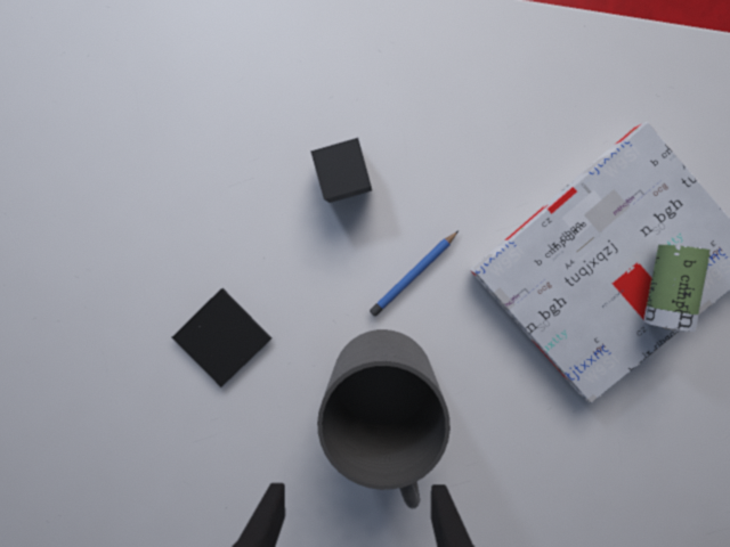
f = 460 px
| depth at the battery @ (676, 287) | 13.2 inches |
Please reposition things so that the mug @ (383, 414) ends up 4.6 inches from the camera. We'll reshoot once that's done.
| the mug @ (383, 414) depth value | 15.7 inches |
